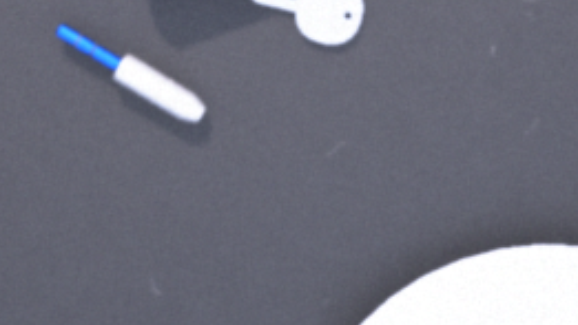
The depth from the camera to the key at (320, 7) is 41.3 cm.
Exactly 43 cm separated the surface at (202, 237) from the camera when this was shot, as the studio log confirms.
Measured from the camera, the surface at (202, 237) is 43 cm away.
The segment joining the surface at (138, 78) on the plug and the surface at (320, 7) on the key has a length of 7.9 cm.
